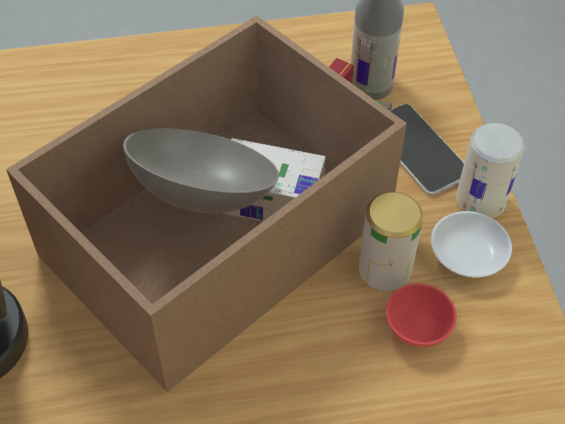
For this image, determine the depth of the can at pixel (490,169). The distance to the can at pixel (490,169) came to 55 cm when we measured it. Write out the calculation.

Depth = 55.0 cm (your figure)
So the depth is 55.0 cm.
